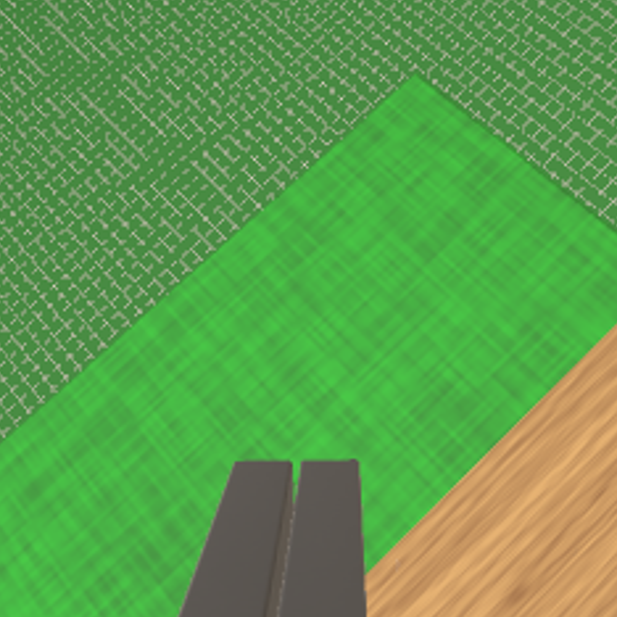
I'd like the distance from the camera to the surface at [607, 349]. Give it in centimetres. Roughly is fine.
Around 47 centimetres
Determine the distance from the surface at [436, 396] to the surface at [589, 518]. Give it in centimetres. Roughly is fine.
Around 8 centimetres
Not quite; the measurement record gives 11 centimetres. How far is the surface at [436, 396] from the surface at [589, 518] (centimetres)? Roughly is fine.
11 centimetres
